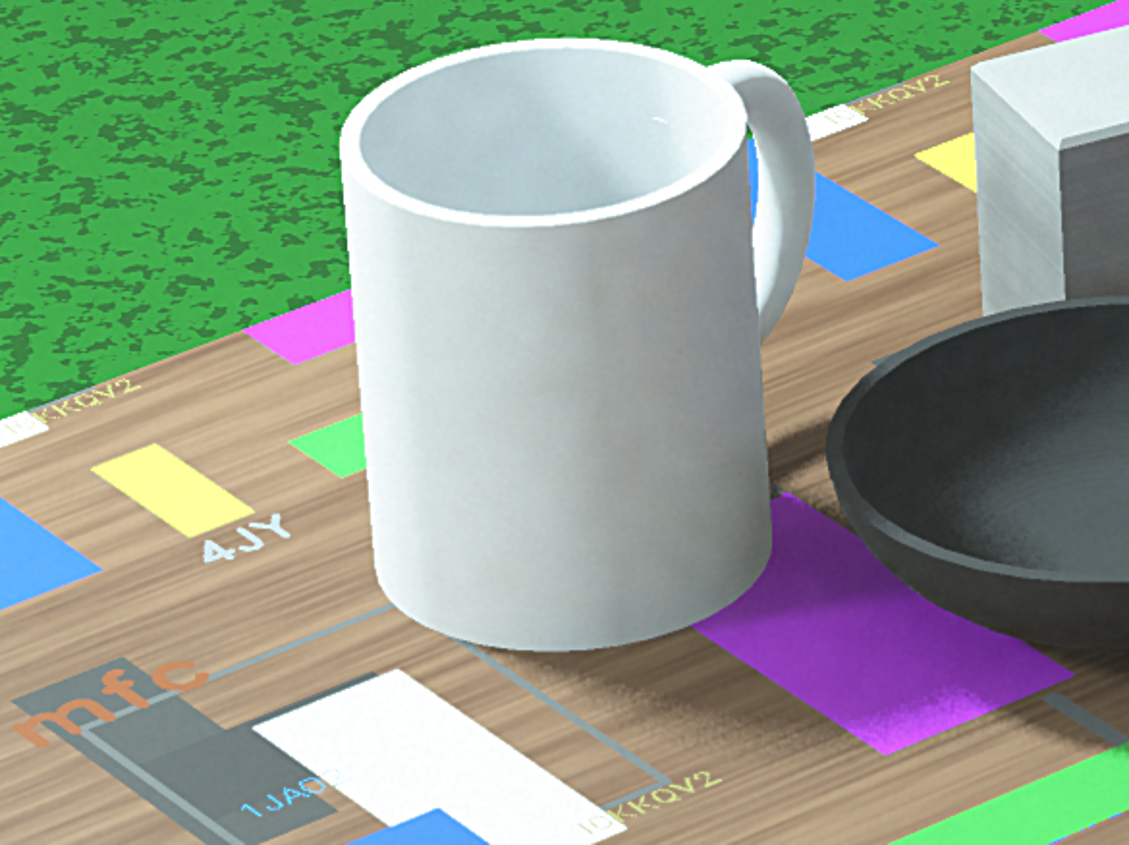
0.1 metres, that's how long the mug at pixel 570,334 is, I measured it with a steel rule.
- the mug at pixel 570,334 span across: 0.07 metres
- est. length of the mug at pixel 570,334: 0.1 metres
